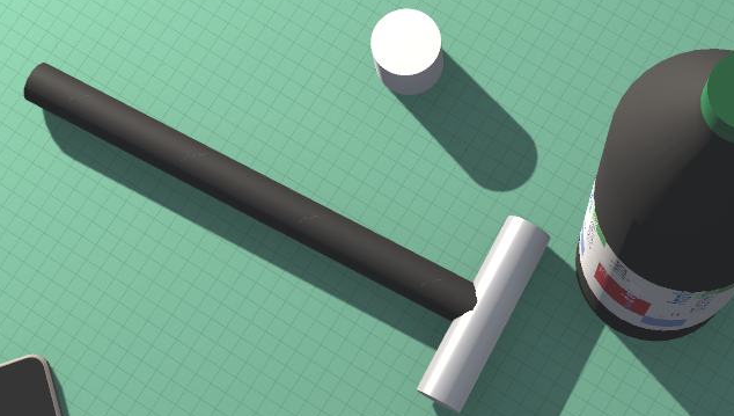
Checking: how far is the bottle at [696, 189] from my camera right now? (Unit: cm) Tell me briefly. The bottle at [696, 189] sits 53.3 cm from the camera.
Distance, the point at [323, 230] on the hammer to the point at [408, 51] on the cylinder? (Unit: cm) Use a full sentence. The 3D distance between the point at [323, 230] on the hammer and the point at [408, 51] on the cylinder comes to 11.2 cm.
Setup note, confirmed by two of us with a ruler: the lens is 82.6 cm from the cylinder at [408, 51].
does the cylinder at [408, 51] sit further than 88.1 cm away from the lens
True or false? false
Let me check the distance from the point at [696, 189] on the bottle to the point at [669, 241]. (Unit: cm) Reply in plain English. Straight-line distance, the point at [696, 189] on the bottle to the point at [669, 241]: 3.4 cm.
